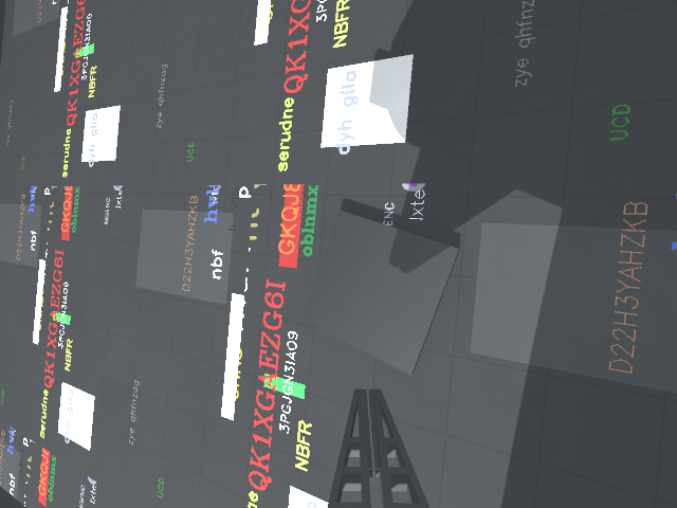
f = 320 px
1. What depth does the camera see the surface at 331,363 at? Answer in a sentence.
The surface at 331,363 sits 200 mm from the camera.
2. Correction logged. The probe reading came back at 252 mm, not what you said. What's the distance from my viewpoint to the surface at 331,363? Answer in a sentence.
The z-distance from the camera to the surface at 331,363 is 252 mm.
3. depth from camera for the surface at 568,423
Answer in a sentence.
The z-distance from the camera to the surface at 568,423 is 188 mm.
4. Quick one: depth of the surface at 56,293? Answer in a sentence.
Relative to the camera, the surface at 56,293 sits at a depth of 418 mm.
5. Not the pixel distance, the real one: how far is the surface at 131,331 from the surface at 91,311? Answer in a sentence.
The segment joining the surface at 131,331 and the surface at 91,311 has a length of 77 mm.
